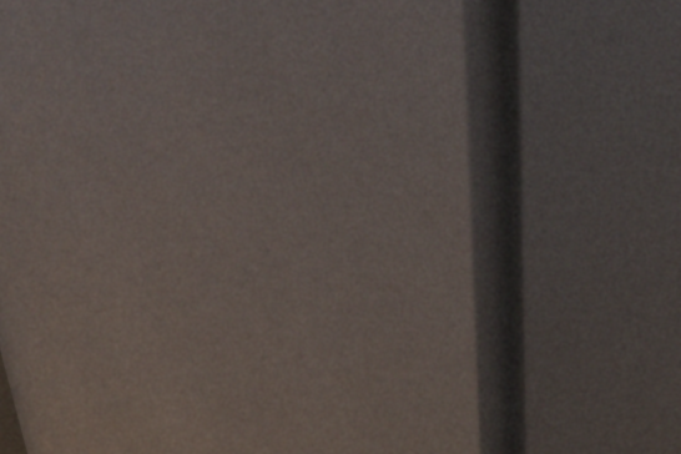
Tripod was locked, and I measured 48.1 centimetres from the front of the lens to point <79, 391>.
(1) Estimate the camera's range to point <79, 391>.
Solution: 48.1 centimetres
